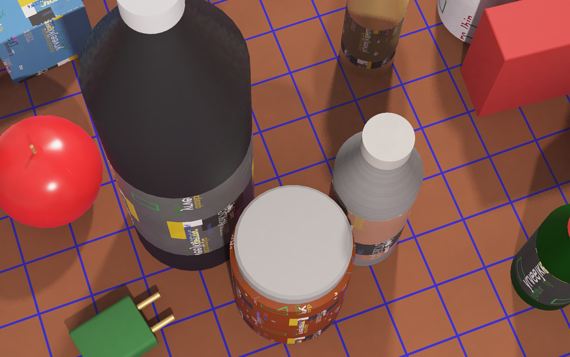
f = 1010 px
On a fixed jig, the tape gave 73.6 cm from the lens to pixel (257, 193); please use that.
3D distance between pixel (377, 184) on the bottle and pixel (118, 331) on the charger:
21.3 cm
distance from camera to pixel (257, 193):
73.6 cm
